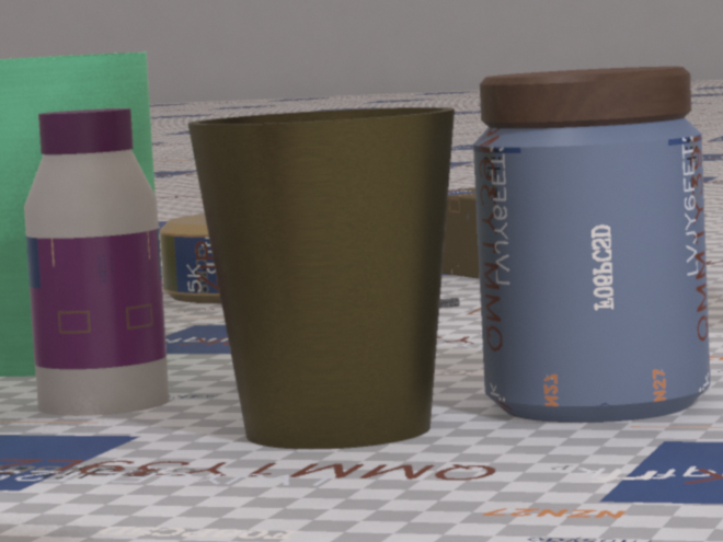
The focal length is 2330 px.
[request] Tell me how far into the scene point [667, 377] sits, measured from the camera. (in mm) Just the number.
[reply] 681
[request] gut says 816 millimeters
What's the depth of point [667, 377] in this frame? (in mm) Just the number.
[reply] 681
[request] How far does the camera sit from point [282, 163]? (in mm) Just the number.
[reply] 645
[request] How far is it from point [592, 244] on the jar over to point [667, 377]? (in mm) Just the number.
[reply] 46
